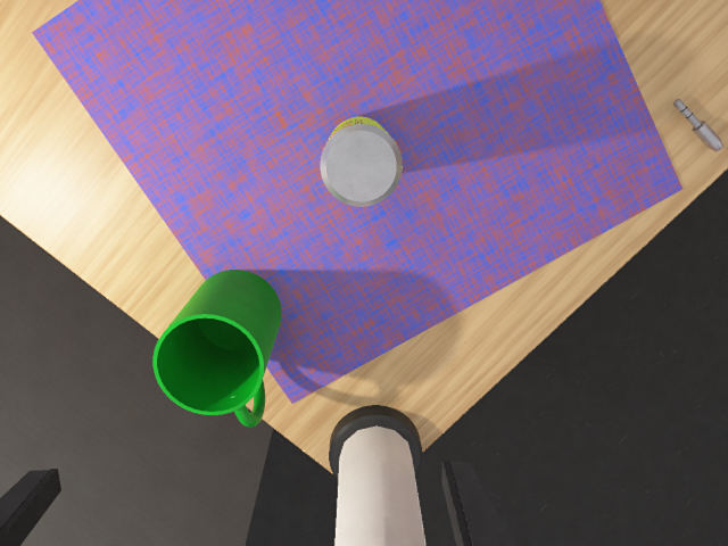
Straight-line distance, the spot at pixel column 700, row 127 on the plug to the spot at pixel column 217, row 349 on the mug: 458 millimetres.
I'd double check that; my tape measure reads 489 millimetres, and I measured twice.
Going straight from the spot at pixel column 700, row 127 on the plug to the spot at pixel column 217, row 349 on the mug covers 489 millimetres.
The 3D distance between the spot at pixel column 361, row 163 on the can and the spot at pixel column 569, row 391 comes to 1166 millimetres.
